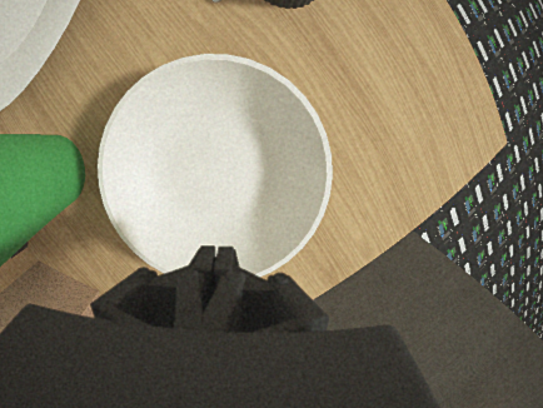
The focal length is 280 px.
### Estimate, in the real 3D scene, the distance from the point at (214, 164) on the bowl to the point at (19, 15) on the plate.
19.9 cm

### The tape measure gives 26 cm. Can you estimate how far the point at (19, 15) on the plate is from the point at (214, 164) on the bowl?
26 cm

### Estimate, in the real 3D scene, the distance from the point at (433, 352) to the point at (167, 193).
60.9 cm

